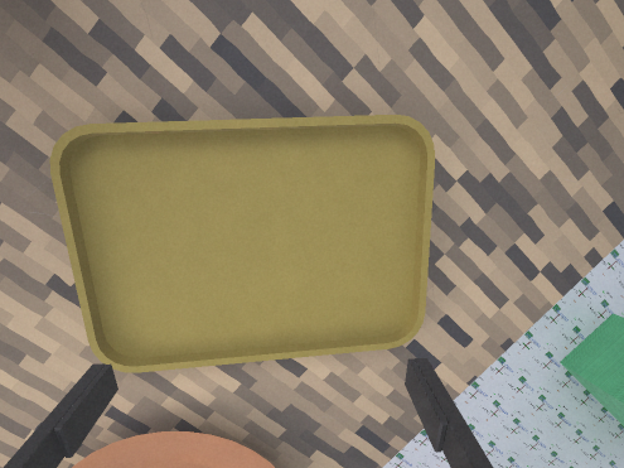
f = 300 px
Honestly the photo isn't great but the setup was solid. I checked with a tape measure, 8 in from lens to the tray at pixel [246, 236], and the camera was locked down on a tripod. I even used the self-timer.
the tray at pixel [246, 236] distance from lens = 8 in.
